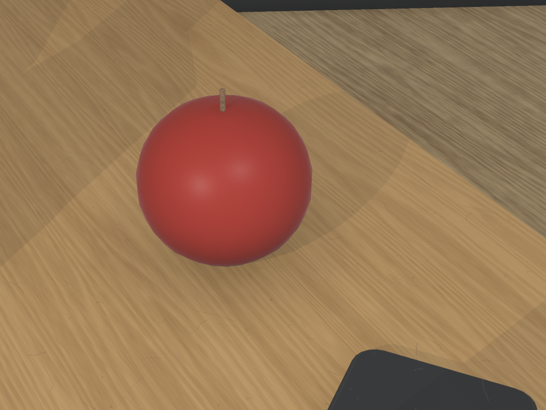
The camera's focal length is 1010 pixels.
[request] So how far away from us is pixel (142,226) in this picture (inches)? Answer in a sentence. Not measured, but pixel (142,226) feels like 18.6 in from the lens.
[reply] The depth at pixel (142,226) is 19.3 in.
